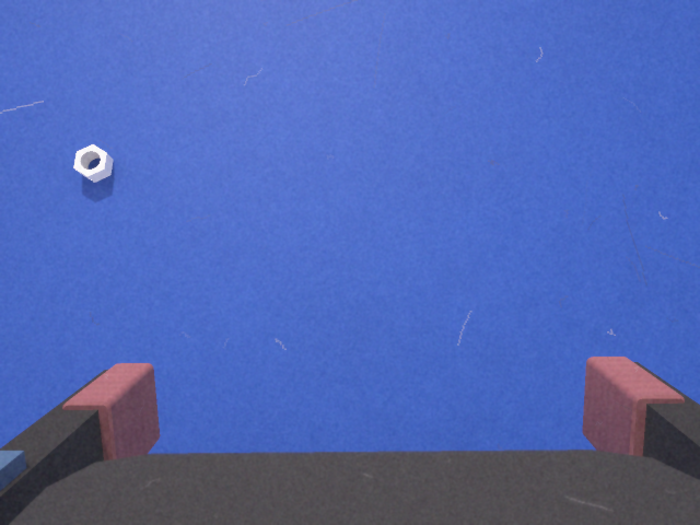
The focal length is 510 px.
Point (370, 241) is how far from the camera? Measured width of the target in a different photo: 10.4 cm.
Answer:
16.2 cm
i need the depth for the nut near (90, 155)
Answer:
16.6 cm
